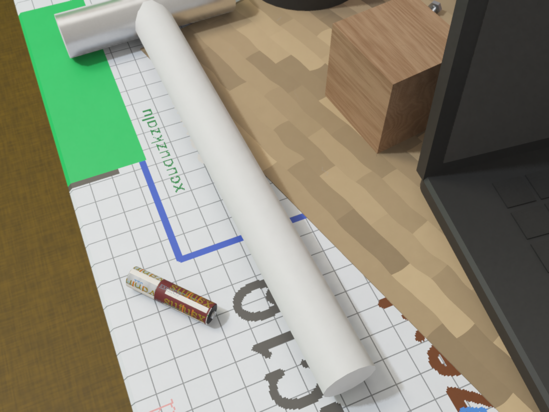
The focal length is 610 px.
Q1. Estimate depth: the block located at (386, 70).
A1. Around 11.9 in.

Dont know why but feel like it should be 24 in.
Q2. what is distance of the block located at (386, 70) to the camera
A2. Around 11.9 in.

